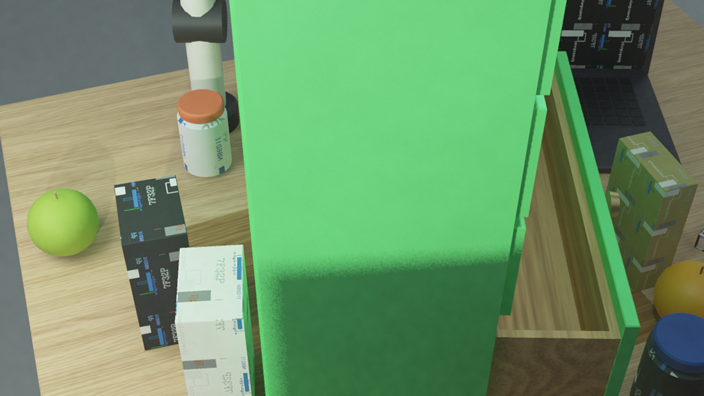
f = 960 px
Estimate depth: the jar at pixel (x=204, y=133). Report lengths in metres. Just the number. 1.187
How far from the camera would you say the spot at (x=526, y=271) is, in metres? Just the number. 0.957
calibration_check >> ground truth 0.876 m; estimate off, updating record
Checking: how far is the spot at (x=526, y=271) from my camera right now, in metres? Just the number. 0.876
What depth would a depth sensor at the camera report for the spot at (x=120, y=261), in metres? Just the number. 1.035
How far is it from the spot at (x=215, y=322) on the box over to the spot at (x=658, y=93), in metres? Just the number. 0.755
